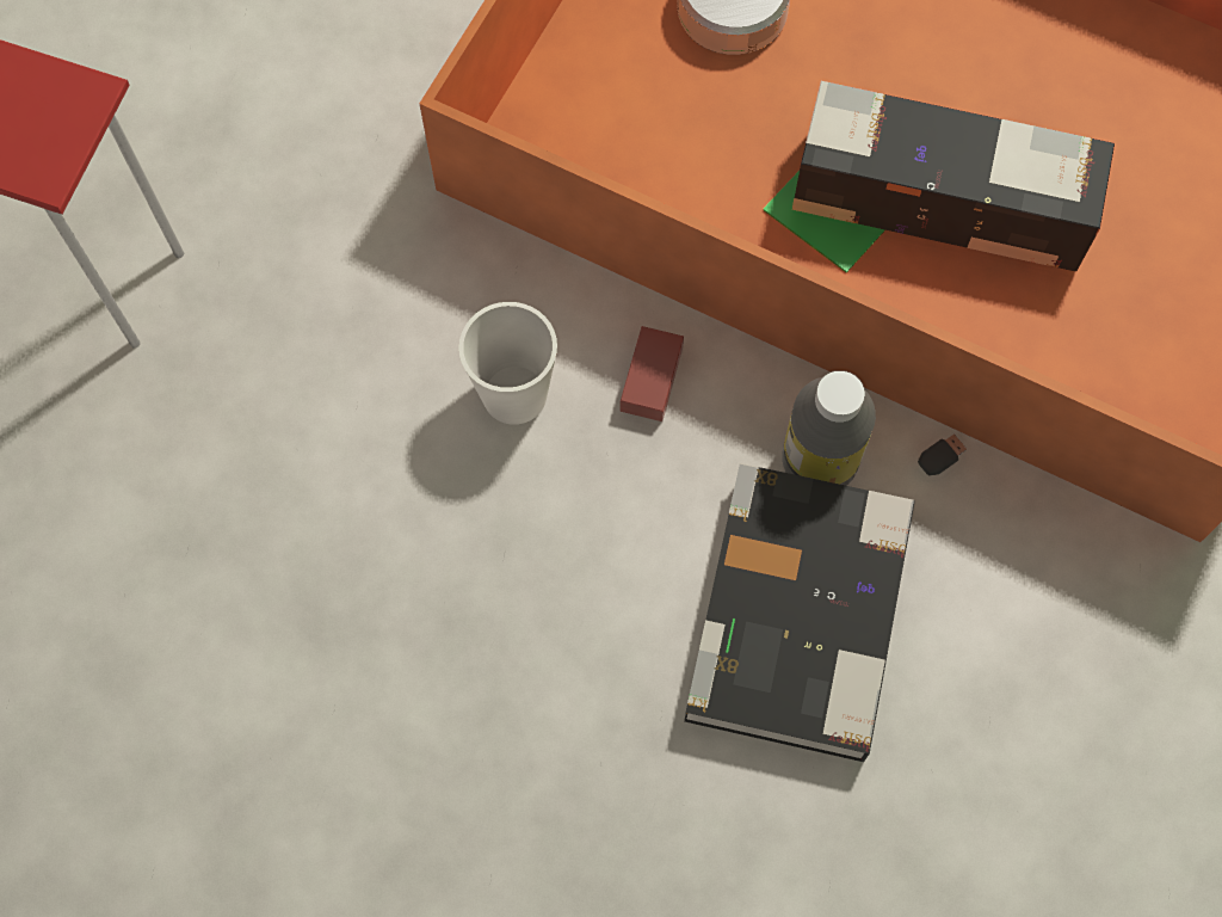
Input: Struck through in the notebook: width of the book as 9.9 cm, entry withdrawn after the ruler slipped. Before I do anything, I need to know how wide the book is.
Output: 12 cm.
